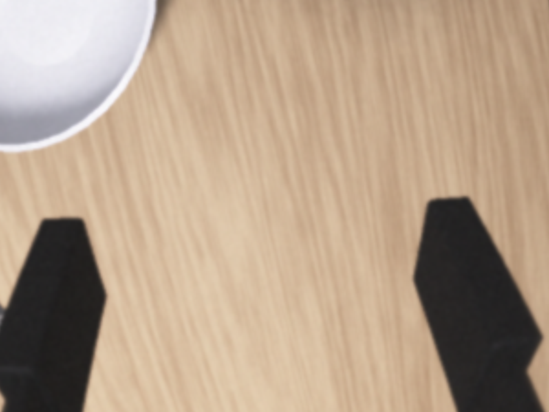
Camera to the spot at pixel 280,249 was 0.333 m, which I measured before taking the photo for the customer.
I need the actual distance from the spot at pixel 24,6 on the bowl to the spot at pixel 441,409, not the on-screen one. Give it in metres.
0.394
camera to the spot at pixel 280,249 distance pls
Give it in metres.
0.333
